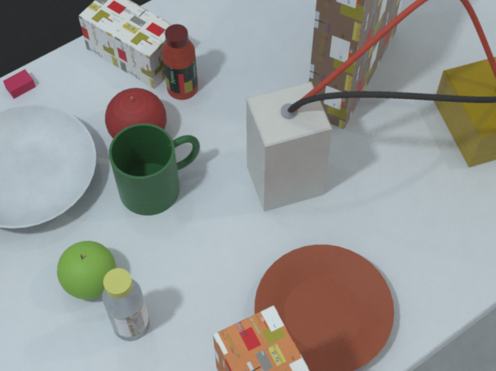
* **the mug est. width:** 9 centimetres.
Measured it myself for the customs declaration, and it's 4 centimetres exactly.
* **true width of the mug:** 4 centimetres.
